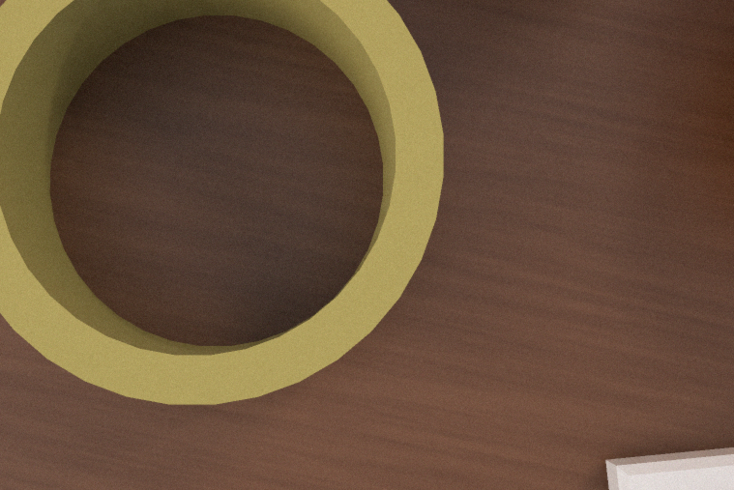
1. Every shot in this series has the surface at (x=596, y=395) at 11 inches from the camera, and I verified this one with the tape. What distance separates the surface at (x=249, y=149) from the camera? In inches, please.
11 inches
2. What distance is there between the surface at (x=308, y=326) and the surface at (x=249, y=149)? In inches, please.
2.5 inches
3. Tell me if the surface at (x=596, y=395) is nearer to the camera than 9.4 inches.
nope
